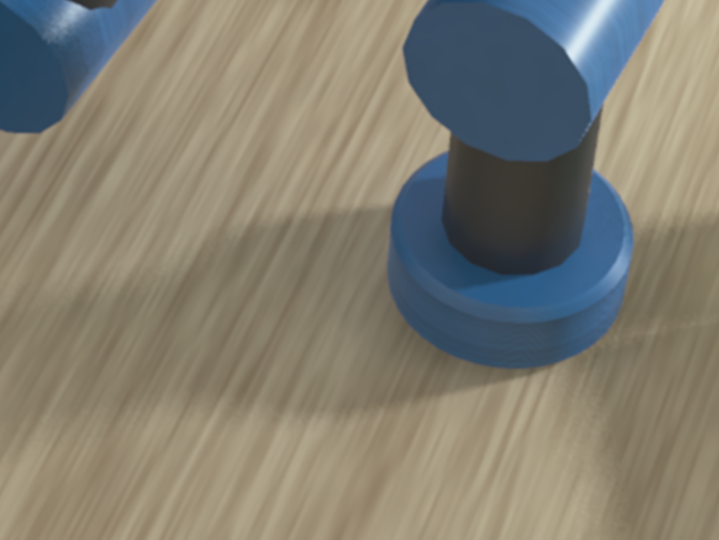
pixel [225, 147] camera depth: 107 centimetres
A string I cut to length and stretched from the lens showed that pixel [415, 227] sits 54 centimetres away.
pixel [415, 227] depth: 54 centimetres
